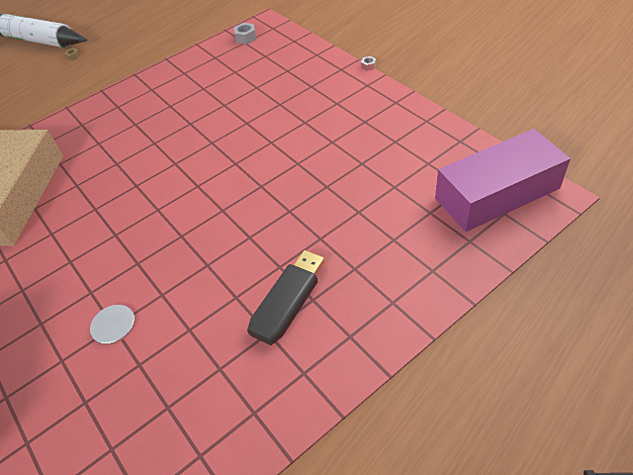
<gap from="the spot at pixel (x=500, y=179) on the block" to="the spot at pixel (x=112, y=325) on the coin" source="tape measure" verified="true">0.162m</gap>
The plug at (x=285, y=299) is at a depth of 0.206m.
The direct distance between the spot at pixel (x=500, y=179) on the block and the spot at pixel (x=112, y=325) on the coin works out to 0.162m.
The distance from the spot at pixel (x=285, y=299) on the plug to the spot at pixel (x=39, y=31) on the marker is 0.264m.
